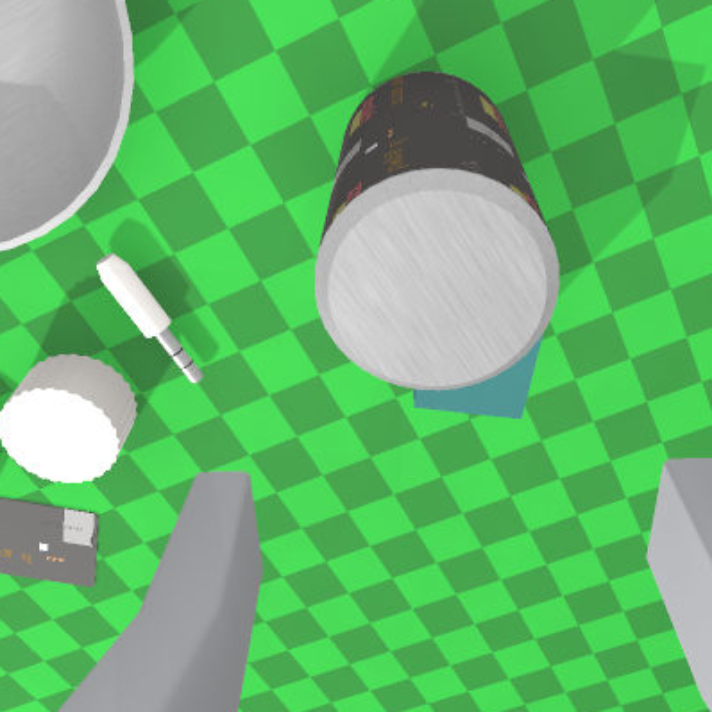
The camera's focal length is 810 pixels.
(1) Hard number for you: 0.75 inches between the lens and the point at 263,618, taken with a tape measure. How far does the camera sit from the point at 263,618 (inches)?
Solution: About 18.1 inches, going by the photo. Is 0.75 inches a typo?
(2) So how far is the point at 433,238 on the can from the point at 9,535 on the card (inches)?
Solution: Around 12.9 inches.
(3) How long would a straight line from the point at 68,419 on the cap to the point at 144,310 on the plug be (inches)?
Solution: About 2.3 inches apart.
